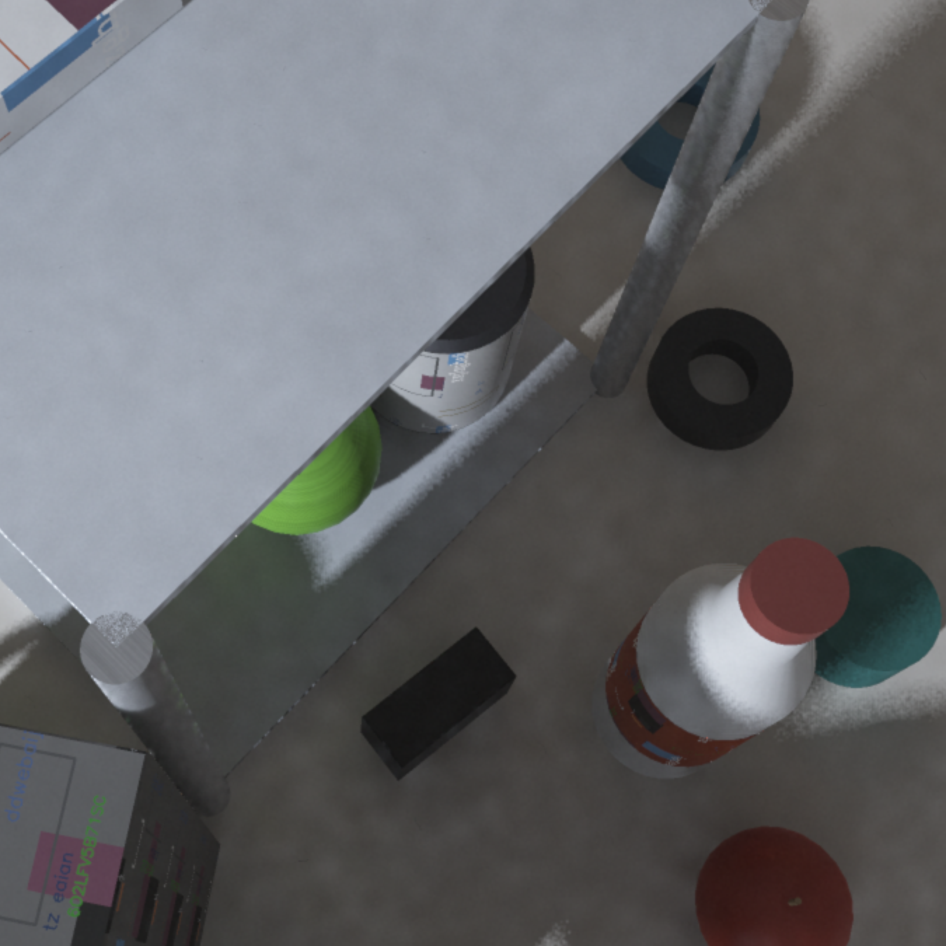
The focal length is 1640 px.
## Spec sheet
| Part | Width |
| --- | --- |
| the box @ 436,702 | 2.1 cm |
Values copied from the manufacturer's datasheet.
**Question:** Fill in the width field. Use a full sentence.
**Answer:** The physical width of the box @ 436,702 comes out to 2.1 cm.

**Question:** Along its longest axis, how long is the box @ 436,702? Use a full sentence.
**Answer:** The longest visible dimension of the box @ 436,702 is 4.8 cm.

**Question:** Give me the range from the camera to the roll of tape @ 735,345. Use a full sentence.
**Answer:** The z-distance from the camera to the roll of tape @ 735,345 is 57 cm.

